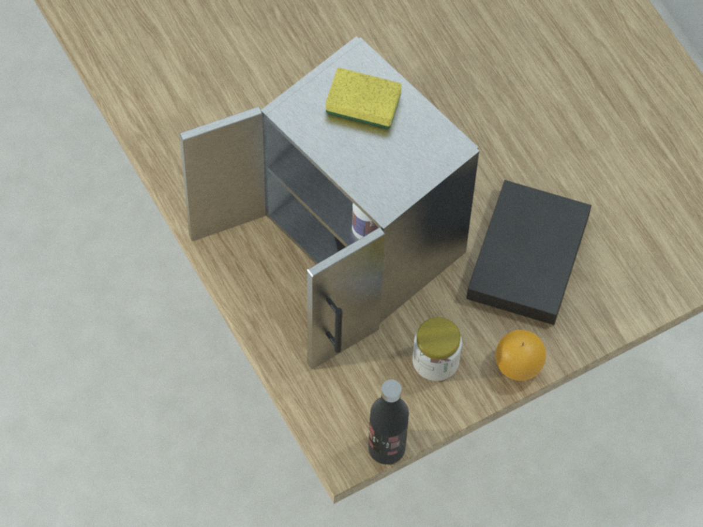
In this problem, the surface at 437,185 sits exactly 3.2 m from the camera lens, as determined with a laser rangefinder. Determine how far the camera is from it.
3.2 m
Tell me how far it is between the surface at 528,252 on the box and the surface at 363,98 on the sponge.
about 0.39 m
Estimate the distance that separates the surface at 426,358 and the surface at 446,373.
about 0.05 m
